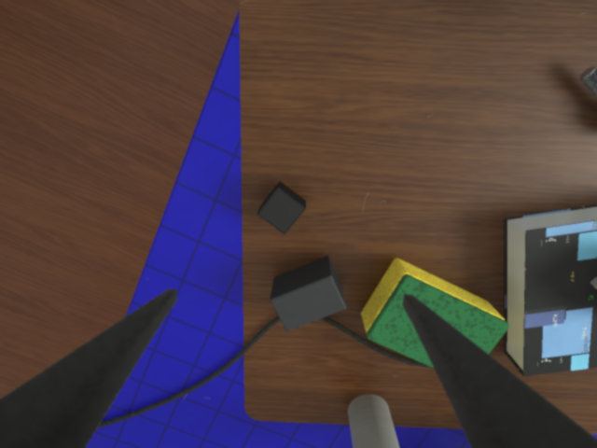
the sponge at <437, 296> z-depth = 10.7 in.
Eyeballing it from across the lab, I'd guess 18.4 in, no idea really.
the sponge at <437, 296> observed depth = 10.7 in.
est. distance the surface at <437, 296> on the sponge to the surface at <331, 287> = 3 in.
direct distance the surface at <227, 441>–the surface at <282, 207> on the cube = 9.8 in.
